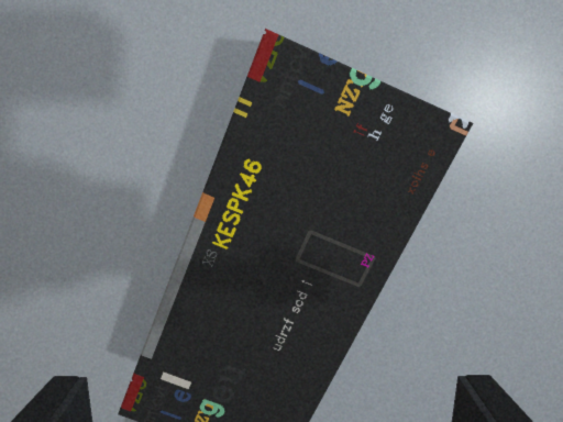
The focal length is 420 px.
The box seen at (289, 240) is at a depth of 147 millimeters.
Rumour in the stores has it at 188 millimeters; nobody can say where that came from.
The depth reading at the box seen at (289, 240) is 147 millimeters.
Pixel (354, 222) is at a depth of 144 millimeters.
